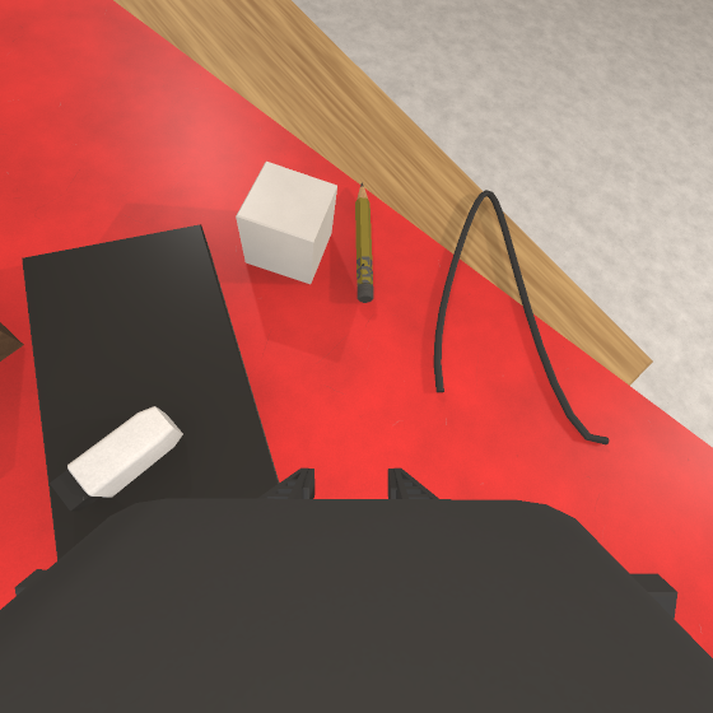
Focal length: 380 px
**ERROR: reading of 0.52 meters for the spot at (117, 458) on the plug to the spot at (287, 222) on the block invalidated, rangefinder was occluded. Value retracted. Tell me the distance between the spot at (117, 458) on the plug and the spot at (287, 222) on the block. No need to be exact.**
Roughly 0.13 meters.

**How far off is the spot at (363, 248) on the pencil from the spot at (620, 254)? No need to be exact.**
Roughly 1.47 meters.

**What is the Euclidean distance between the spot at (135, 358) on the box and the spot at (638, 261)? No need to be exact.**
Roughly 1.64 meters.

